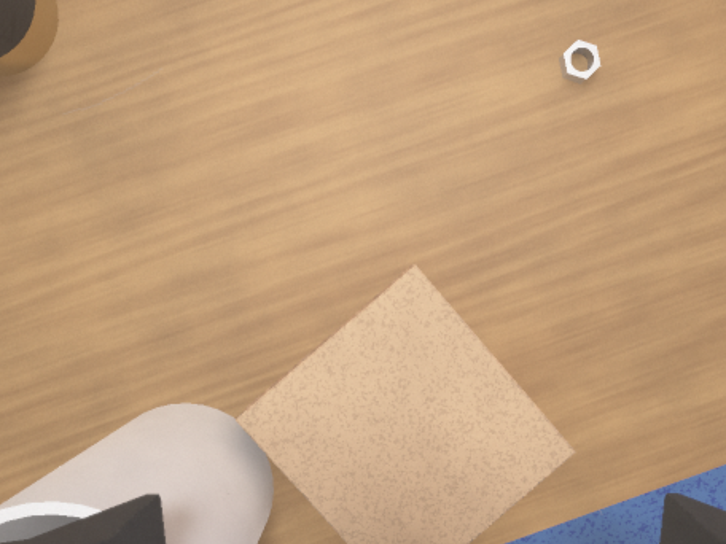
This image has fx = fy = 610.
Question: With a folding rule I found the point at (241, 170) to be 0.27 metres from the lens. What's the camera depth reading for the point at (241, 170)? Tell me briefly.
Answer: The depth is 0.27 metres.

